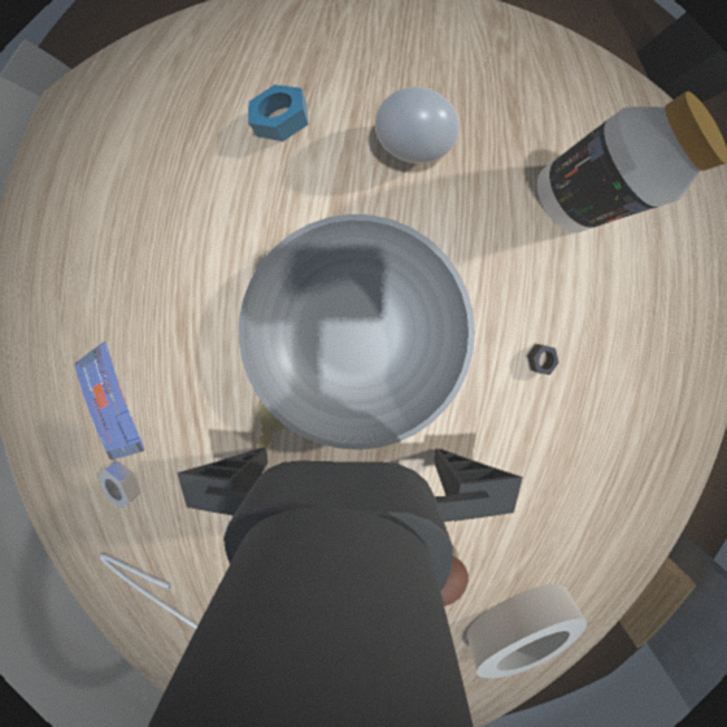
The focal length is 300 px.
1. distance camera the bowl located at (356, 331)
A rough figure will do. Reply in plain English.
The camera is separated from the bowl located at (356, 331) by 15cm.
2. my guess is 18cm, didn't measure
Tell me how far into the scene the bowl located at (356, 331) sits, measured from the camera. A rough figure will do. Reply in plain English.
Measured from the camera, the bowl located at (356, 331) is 15cm away.
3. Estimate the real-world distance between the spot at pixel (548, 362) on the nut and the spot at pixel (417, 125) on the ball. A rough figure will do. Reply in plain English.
As the crow flies, the spot at pixel (548, 362) on the nut to the spot at pixel (417, 125) on the ball is 14cm.
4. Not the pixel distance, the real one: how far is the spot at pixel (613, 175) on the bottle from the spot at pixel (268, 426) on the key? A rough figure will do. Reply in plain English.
The 3D distance between the spot at pixel (613, 175) on the bottle and the spot at pixel (268, 426) on the key comes to 22cm.
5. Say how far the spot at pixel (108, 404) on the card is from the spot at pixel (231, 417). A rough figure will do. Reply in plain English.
The 3D distance between the spot at pixel (108, 404) on the card and the spot at pixel (231, 417) comes to 11cm.
